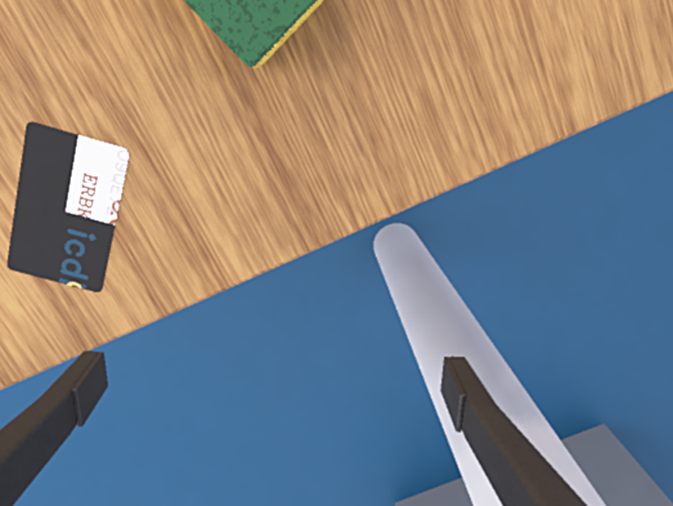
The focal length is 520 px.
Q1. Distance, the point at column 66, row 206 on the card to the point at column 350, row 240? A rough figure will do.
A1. around 78 centimeters

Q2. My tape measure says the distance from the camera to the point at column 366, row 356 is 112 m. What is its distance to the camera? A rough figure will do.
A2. That 112 m doesn't fit this picture. I'd estimate 112 centimeters.

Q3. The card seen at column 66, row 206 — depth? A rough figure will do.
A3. around 28 centimeters

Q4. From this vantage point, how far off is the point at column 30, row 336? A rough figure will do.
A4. around 30 centimeters

